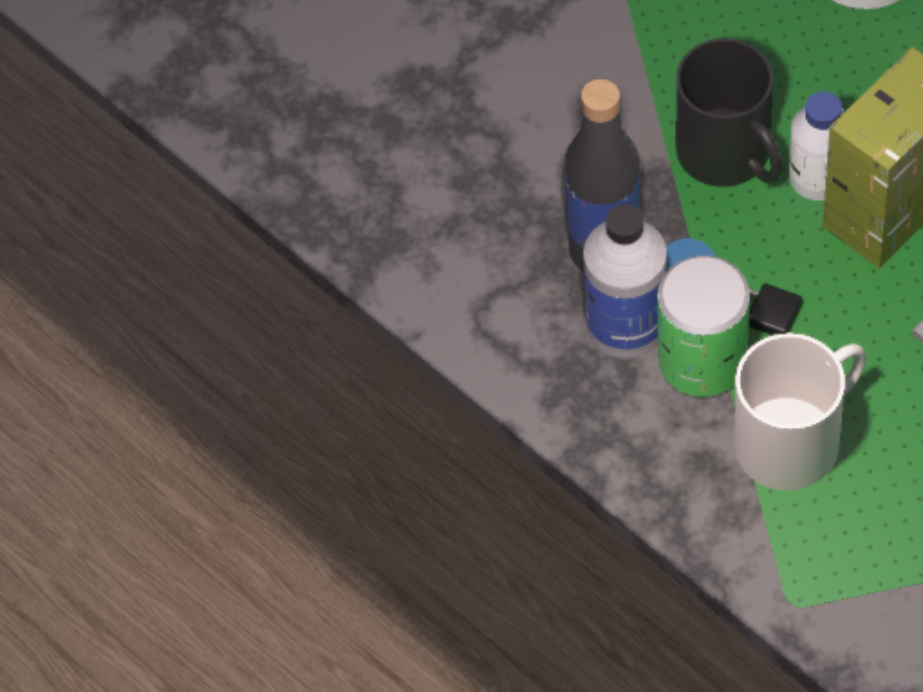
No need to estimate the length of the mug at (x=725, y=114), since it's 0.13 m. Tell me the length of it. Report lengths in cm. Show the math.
Physical size: about 13.0 cm (your figure)
Answer: 13.0 cm
